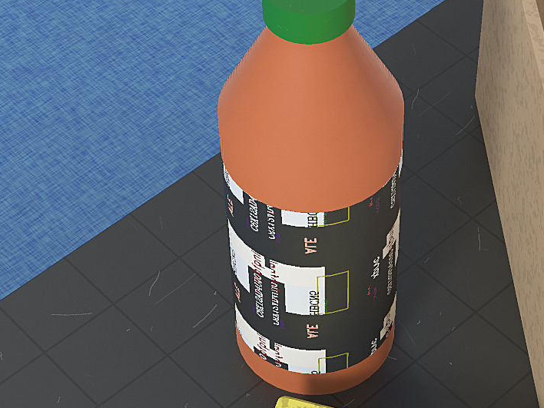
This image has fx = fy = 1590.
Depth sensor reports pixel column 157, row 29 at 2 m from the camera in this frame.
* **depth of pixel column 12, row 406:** 0.73 m
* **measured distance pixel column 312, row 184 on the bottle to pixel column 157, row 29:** 1.41 m
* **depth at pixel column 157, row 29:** 2 m
